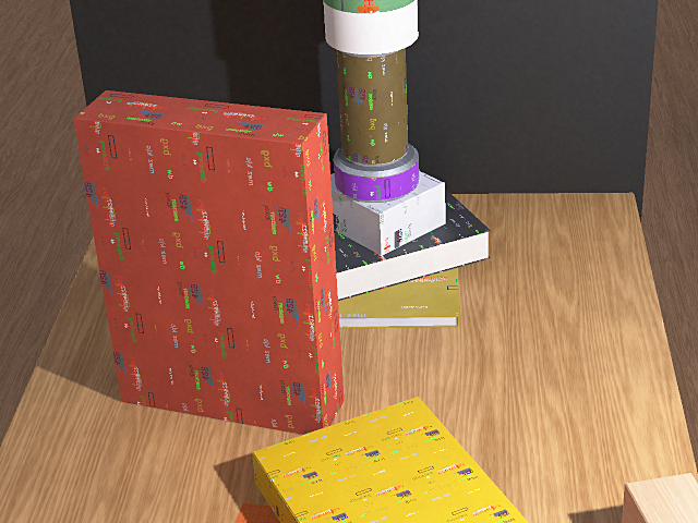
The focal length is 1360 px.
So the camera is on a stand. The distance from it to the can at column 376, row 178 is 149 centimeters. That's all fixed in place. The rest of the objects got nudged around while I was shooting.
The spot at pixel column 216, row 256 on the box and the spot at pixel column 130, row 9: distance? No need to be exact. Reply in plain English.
It comes to 50 centimeters.
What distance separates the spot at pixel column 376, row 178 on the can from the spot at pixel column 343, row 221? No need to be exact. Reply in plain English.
9 centimeters
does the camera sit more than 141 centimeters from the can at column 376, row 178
yep
